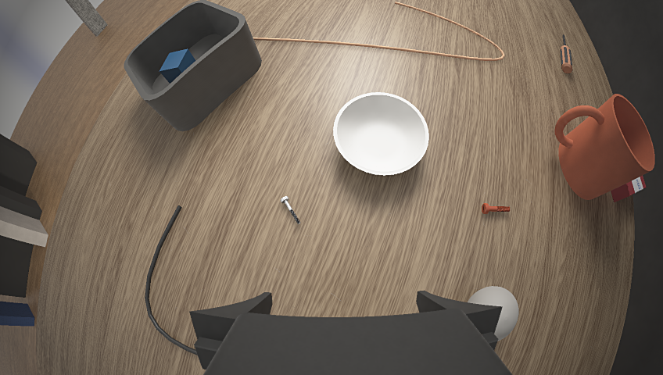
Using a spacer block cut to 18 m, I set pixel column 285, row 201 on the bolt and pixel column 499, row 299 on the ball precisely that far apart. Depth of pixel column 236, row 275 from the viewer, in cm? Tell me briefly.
Somewhere near 20.3cm.
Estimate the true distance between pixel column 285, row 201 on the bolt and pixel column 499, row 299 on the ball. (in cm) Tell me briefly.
About 18.5cm, going by the photo. Is 18 m a typo?
